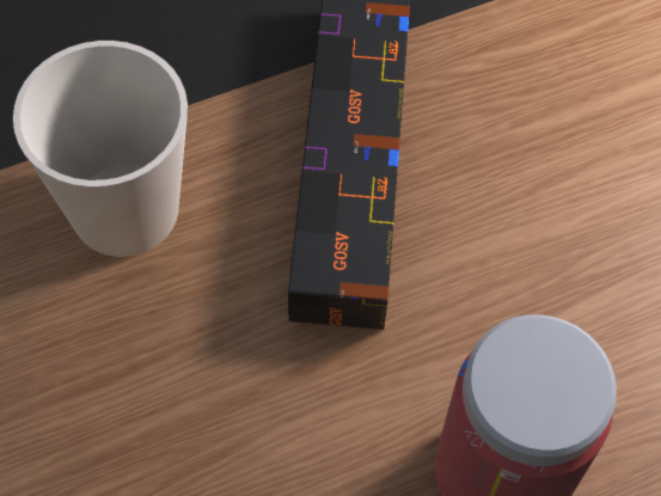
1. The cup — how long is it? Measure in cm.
10.3
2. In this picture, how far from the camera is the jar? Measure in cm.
49.5
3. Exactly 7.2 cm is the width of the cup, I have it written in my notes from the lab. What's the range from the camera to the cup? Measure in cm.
63.7
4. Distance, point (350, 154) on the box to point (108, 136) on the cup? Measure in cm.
11.8
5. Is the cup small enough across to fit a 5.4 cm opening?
no
